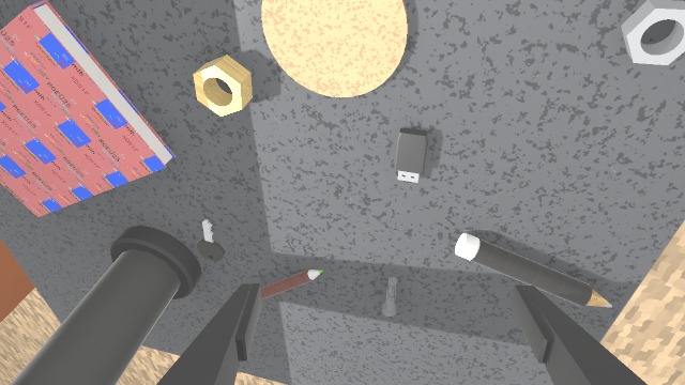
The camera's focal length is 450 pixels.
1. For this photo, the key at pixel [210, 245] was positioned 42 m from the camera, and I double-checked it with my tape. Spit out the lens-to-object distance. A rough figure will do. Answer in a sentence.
That 42 m doesn't fit this picture. I'd estimate 42 centimetres.
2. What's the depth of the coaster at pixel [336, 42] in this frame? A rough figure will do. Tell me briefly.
Close to 26 centimetres.
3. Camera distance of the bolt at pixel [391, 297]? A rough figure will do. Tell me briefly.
39 centimetres, roughly.
